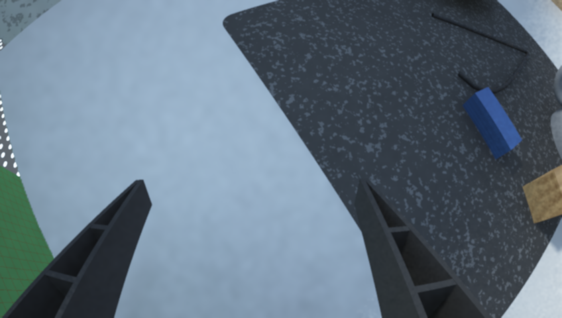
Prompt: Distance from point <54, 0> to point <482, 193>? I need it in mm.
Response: 559 mm

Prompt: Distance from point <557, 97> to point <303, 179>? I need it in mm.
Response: 280 mm

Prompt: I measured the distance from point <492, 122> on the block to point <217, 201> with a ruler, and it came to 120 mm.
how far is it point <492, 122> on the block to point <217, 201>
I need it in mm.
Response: 120 mm

